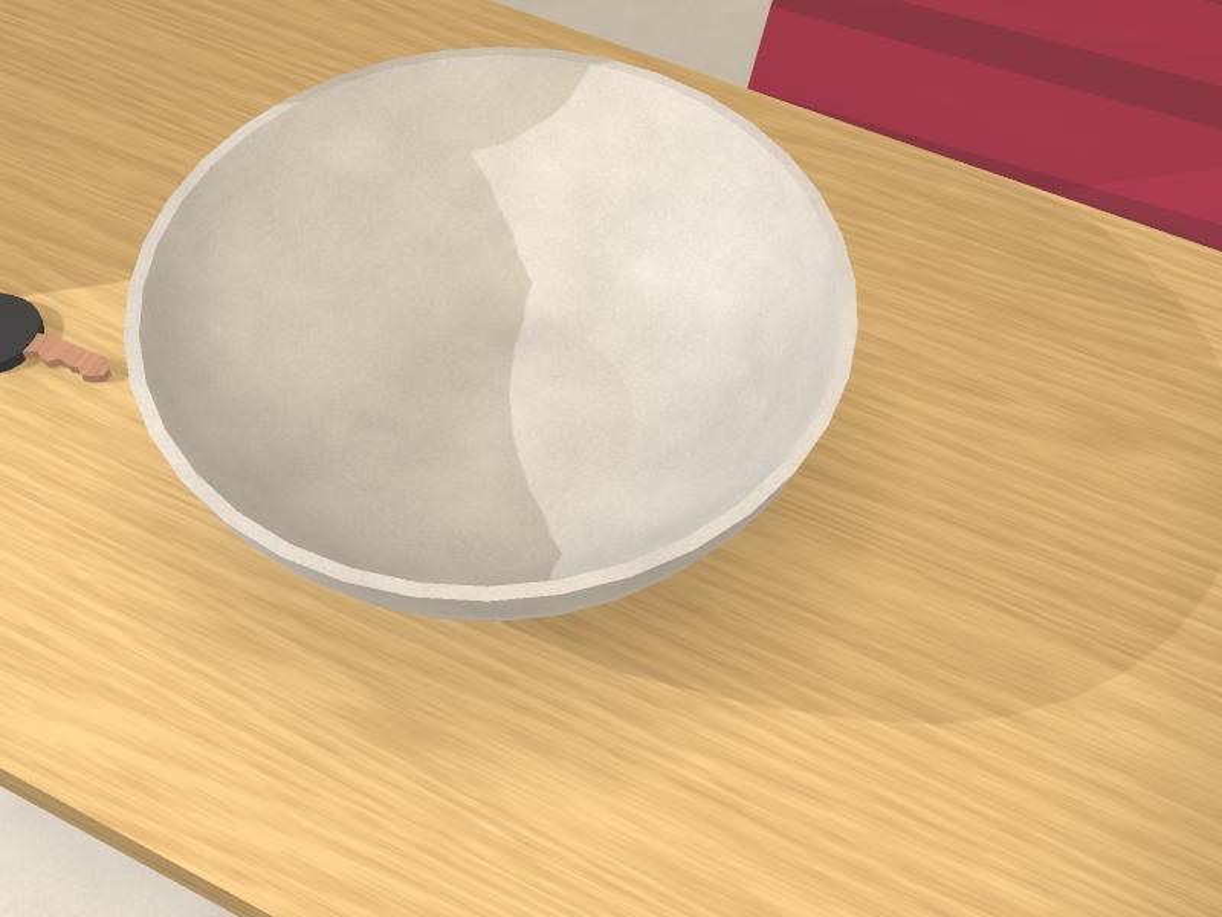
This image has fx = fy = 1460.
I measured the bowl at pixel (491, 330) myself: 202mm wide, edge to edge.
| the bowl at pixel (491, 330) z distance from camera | 486mm |
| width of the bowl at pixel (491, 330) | 202mm |
